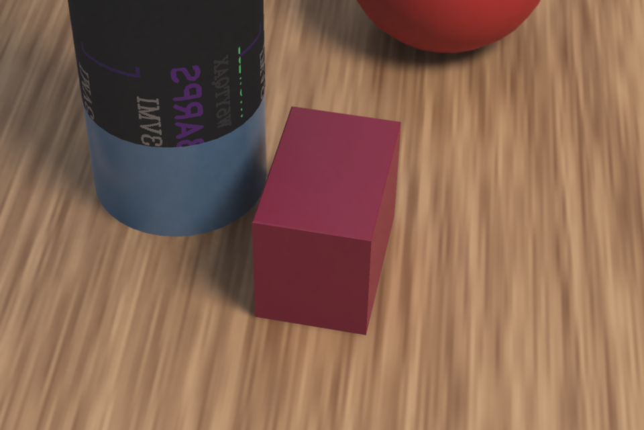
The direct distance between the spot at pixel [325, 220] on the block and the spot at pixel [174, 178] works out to 6.1 centimetres.
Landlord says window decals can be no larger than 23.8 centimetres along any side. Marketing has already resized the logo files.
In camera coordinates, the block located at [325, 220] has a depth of 40.2 centimetres.
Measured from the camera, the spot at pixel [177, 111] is 41.9 centimetres away.
